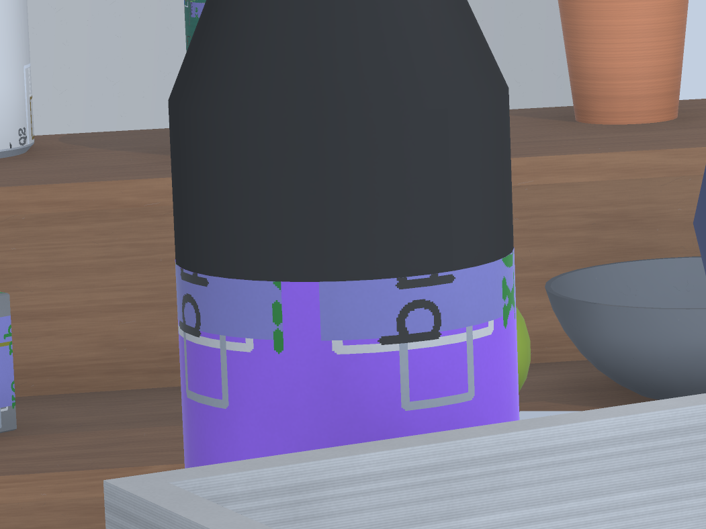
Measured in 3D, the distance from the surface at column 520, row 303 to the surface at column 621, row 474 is 118 centimeters.
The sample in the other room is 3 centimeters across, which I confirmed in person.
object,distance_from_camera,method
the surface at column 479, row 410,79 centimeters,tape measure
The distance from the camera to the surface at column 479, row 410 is 79 centimeters.
